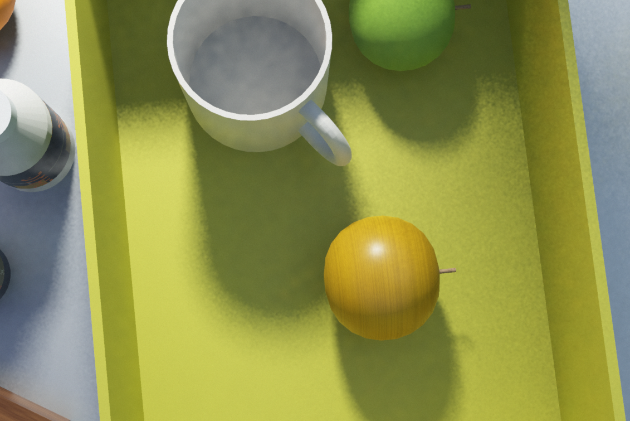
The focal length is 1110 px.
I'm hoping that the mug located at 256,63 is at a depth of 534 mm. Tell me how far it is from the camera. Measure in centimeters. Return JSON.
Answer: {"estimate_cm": 68.7}
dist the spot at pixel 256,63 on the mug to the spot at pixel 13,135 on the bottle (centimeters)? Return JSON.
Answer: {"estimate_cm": 16.6}
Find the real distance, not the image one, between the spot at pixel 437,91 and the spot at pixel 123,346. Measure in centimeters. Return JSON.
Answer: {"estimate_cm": 24.8}
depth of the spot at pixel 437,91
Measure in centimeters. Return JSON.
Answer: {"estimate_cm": 69.1}
